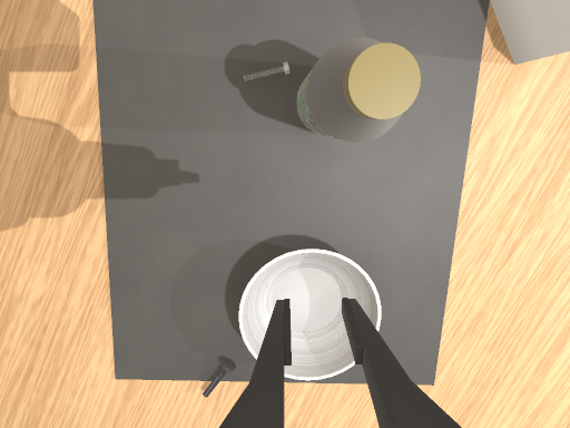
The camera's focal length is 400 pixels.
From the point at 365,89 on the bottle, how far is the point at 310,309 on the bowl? 23.9 cm.
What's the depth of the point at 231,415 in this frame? 8.5 cm.
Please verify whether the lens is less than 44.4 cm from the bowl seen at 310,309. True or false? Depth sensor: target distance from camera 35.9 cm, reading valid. True.
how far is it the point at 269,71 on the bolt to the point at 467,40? 15.9 cm.
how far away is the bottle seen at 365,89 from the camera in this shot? 16.3 cm.
